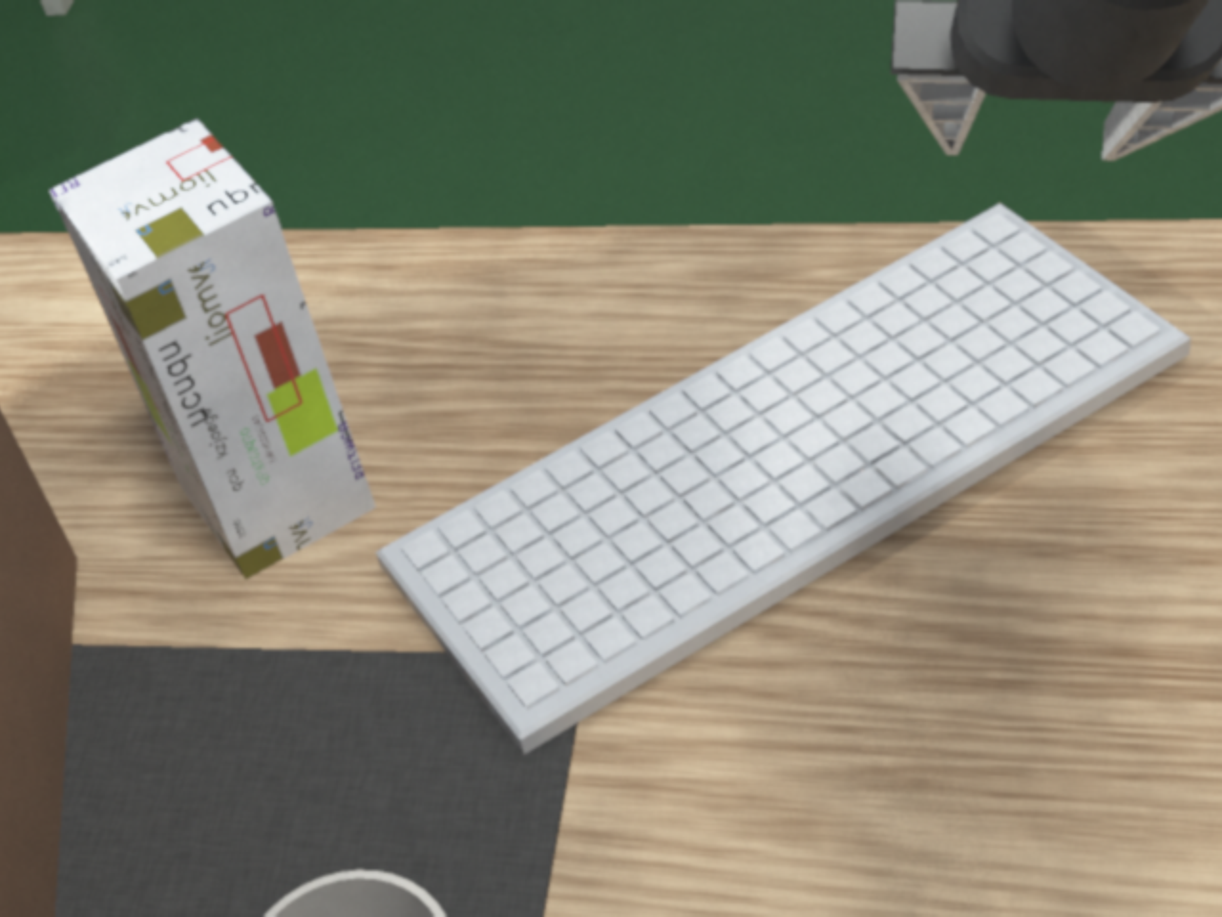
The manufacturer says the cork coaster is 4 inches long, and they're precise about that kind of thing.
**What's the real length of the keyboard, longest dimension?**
14 inches.

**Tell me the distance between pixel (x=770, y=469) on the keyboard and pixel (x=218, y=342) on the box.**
9.7 inches.

